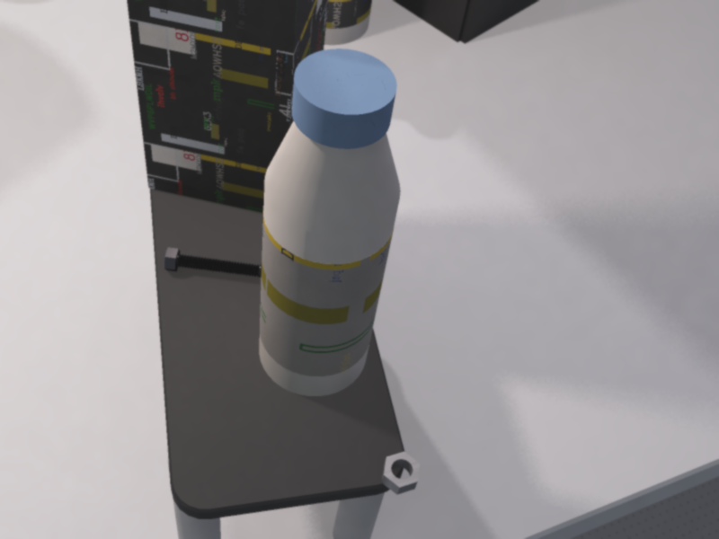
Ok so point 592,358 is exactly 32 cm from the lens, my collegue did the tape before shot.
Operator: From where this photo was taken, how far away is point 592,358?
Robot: 32 cm.
